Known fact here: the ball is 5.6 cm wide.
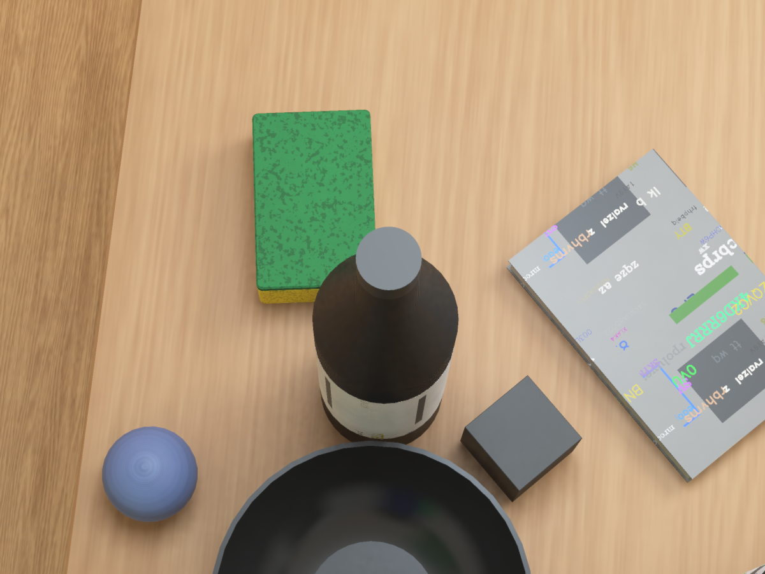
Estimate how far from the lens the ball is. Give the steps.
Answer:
Real size ≈ 5.6 cm, as given
Endpoints: (102, 474), (197, 474)
Size in the image = 197 − 102 = 95 px
Focal length ≈ 1720 px
Depth = focal length × real size / size in the image = 1720 × 5.6 / 95 = 101.4 cm
